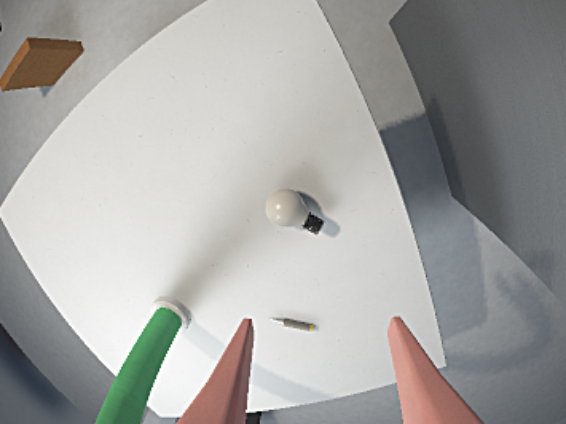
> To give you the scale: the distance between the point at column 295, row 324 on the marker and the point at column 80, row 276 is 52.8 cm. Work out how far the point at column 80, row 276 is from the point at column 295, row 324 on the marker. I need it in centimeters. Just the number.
52.8
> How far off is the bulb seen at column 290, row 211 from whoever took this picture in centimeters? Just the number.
40.5
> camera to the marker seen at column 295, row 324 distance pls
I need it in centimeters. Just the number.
53.1
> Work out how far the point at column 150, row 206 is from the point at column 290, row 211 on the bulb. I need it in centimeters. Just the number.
26.4
